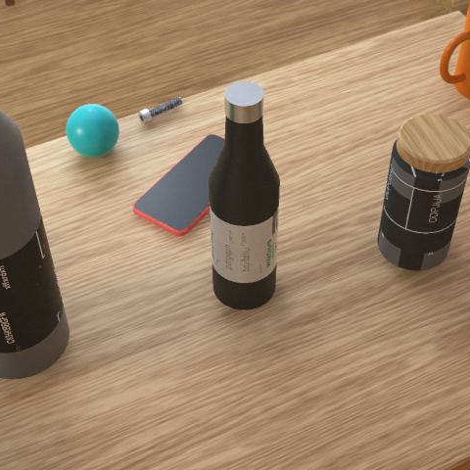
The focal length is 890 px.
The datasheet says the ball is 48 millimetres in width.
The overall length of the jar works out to 135 millimetres.
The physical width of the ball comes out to 48 millimetres.
